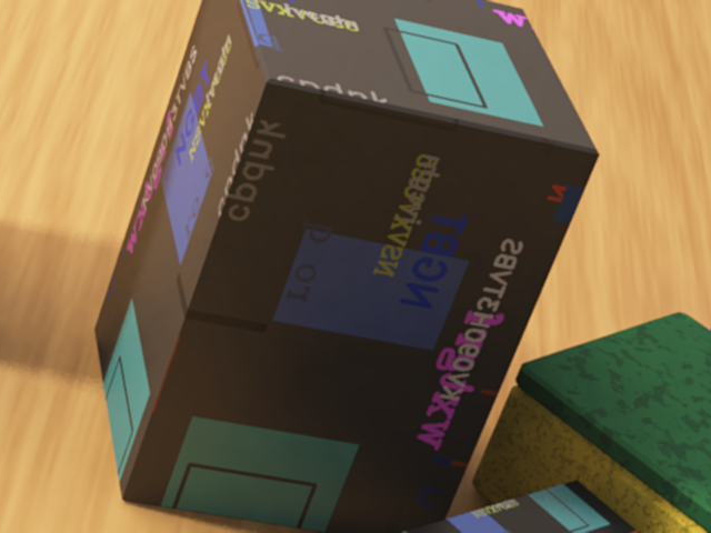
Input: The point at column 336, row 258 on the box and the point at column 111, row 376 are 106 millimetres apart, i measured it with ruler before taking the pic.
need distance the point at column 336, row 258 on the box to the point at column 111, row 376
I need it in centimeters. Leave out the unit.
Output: 10.6
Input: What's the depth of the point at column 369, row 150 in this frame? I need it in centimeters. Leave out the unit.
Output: 67.3
